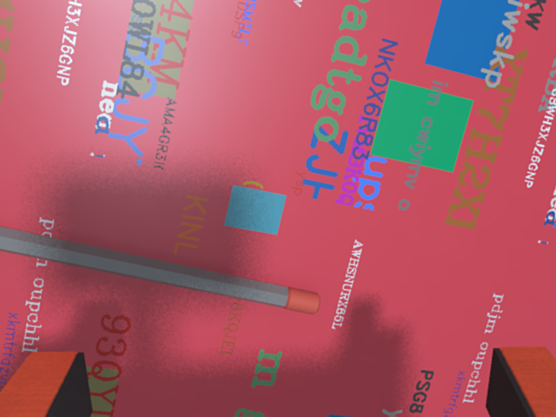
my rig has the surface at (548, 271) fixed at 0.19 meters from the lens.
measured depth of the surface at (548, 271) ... 0.19 meters
